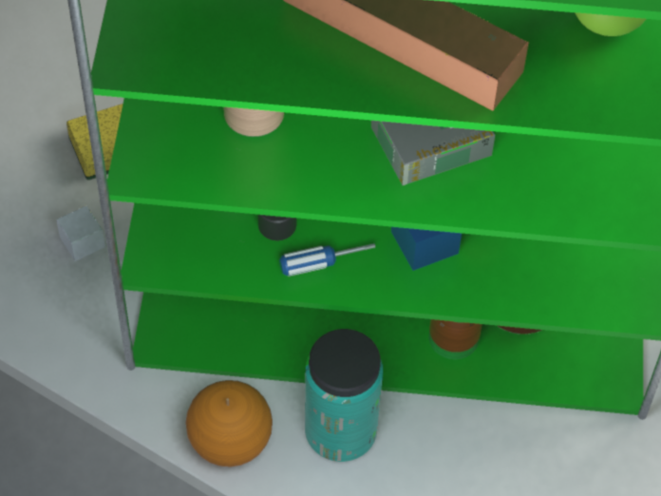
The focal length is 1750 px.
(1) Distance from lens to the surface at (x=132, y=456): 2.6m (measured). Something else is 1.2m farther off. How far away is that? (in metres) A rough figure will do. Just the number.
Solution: 3.8
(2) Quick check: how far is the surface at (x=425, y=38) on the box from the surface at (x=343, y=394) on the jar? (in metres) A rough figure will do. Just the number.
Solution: 0.4
